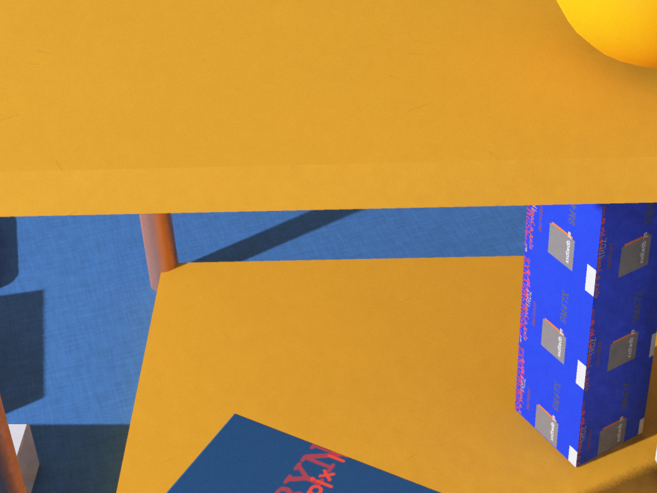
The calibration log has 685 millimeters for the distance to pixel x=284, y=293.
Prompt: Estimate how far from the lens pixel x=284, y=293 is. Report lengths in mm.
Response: 685

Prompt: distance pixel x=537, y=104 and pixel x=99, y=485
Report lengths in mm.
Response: 337

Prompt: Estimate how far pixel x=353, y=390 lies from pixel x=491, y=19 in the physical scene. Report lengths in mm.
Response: 278

